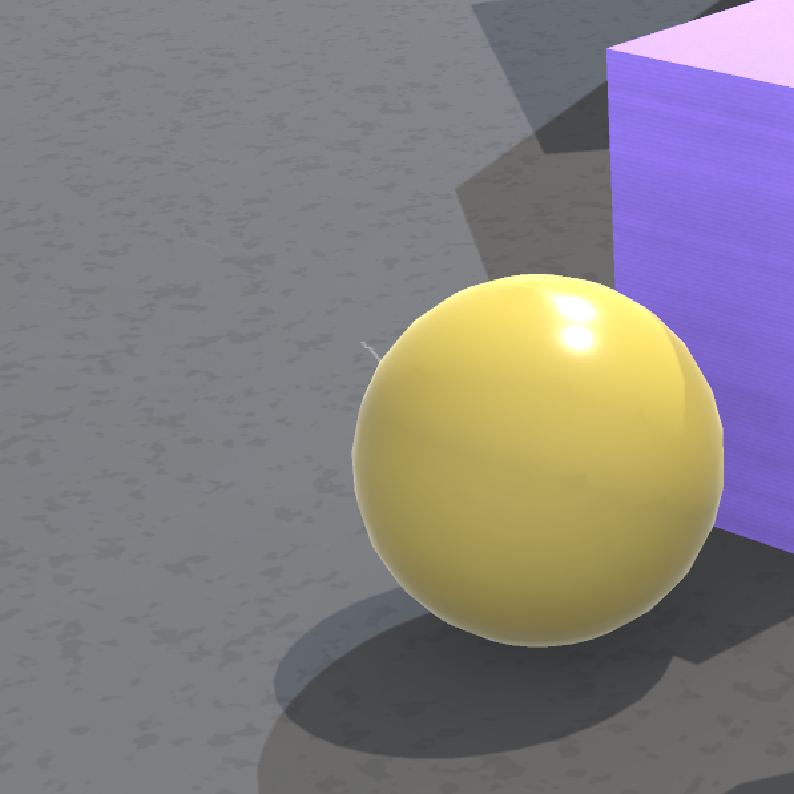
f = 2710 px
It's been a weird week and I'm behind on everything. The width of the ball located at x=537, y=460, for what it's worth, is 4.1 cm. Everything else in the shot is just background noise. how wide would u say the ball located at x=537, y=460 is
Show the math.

Physical size = 4.1 cm (from the question)
Answer: 4.1 cm
